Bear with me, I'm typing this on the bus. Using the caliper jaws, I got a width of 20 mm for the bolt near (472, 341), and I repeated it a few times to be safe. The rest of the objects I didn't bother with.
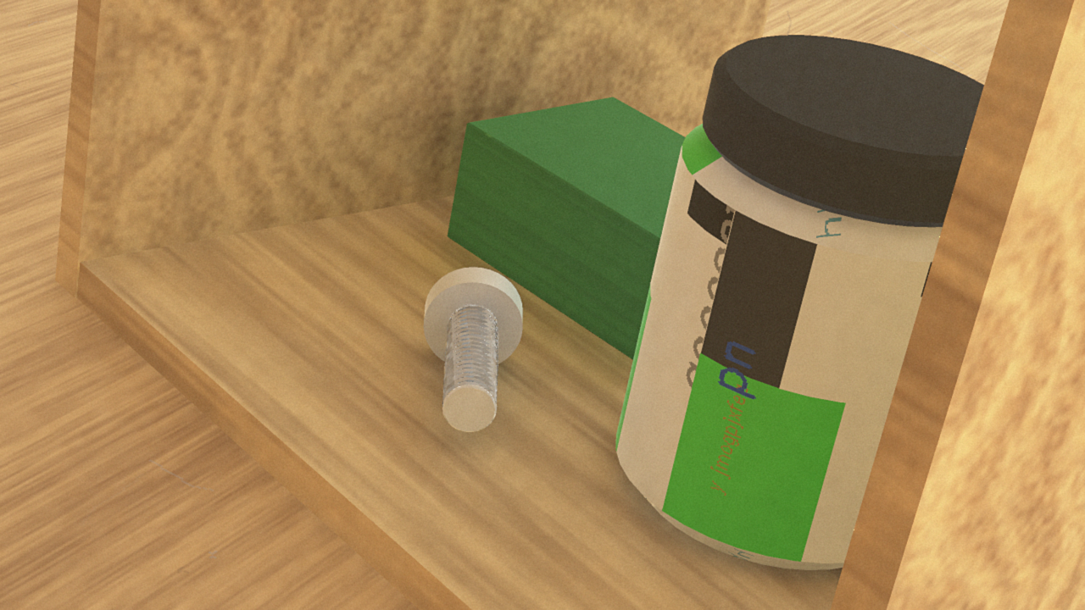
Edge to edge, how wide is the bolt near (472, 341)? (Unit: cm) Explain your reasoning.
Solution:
Actual span ~ 2.0 cm (as stated)
No estimate is needed, so the answer is 2.0 cm.
